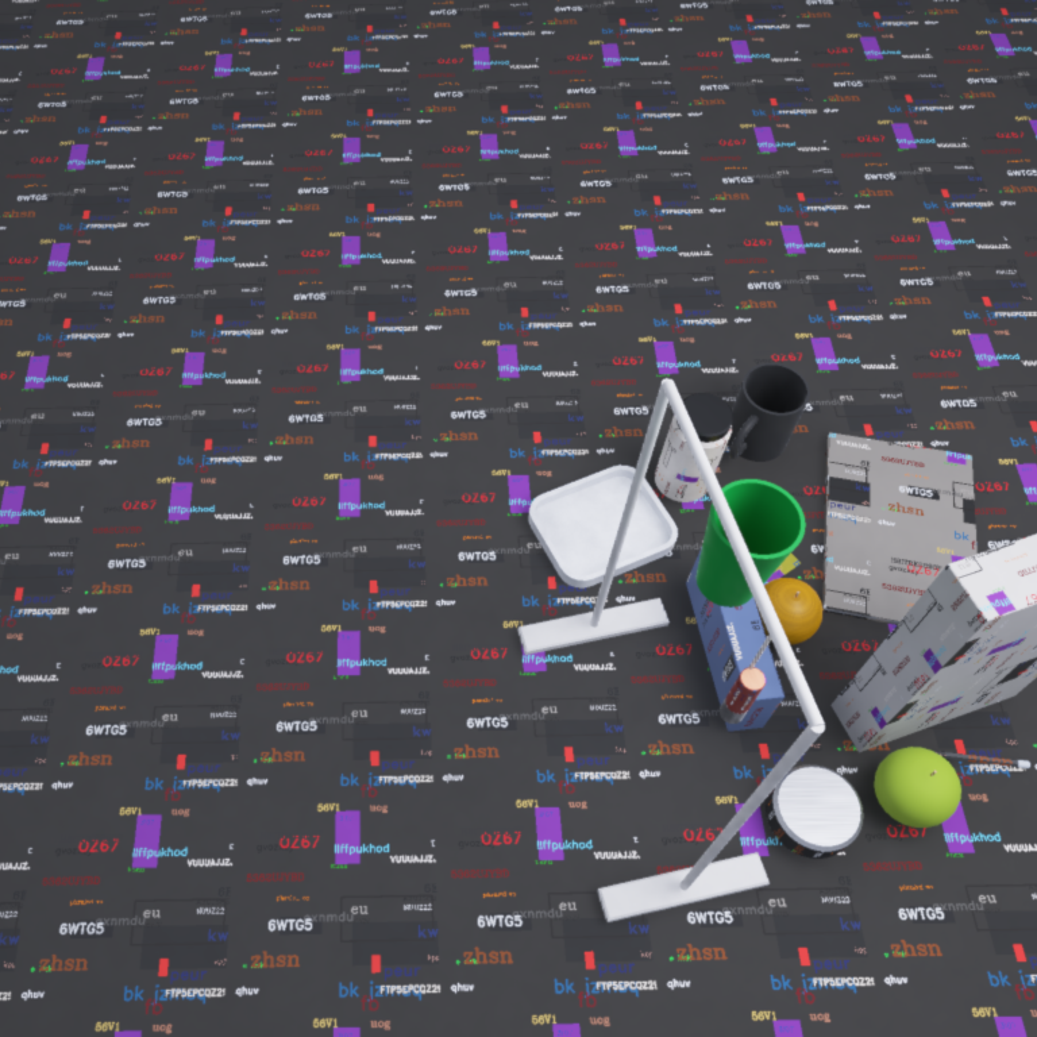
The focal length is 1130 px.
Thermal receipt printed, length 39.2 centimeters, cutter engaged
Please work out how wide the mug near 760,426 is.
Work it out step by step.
Depth ~ 127.7 cm
Opposite edges: (735, 402), (794, 426)
Size in the image = sqrt((794 - 735)**2 + (426 - 402)**2) = 64 px
Actual size = depth * size in the image / focal length = 127.7 * 64 / 1130 = 7.2 cm
